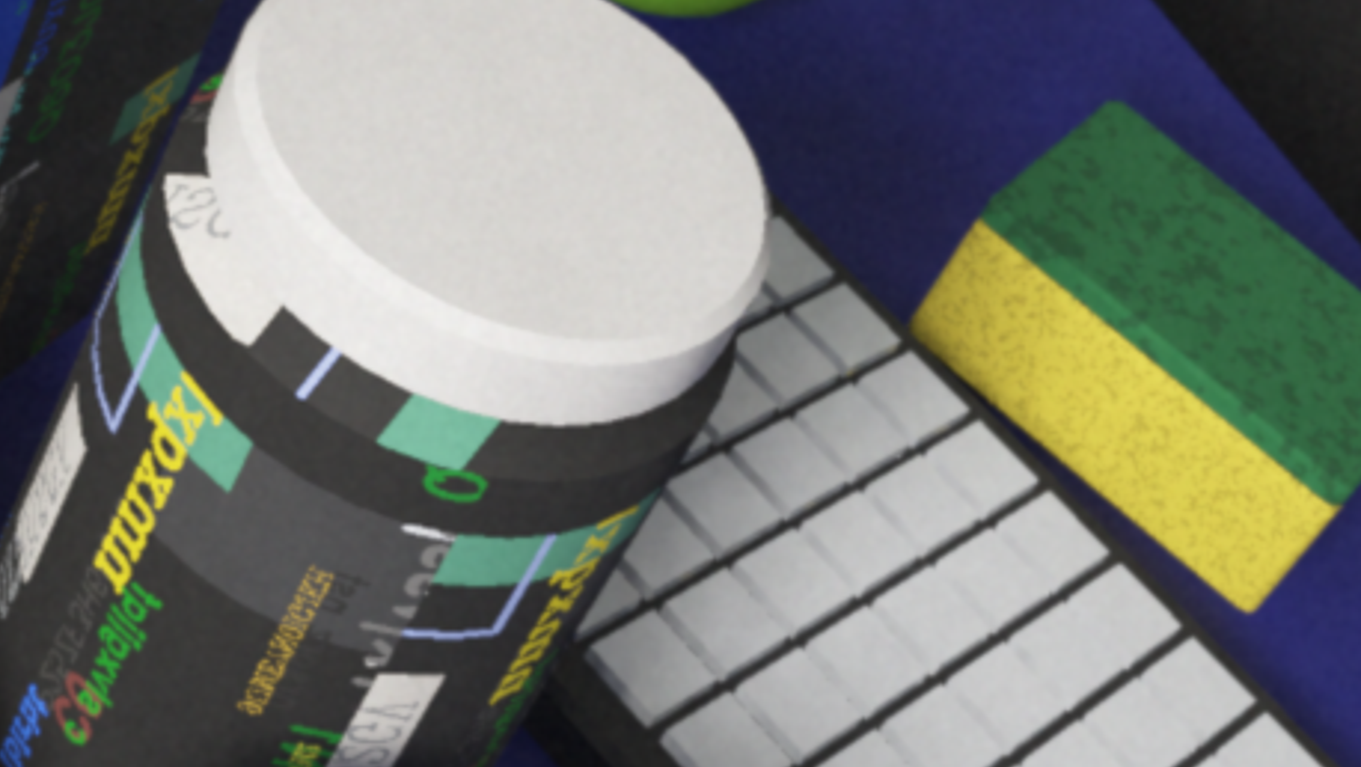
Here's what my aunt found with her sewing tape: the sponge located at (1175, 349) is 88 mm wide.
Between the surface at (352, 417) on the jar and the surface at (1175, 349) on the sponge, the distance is 266 mm.
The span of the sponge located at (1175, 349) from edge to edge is 88 mm.
